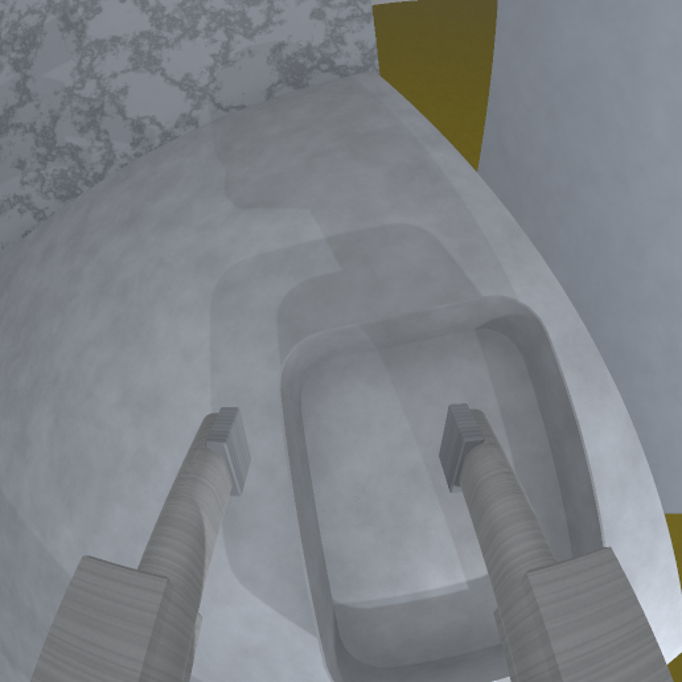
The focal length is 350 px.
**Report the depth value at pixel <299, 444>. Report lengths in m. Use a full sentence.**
Pixel <299, 444> has a depth from the camera of 0.272 m.

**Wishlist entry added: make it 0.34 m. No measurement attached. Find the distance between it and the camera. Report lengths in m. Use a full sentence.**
Pixel <299, 444> has a depth from the camera of 0.272 m.

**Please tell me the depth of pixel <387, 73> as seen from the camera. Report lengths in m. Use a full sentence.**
Pixel <387, 73> has a depth from the camera of 1.847 m.

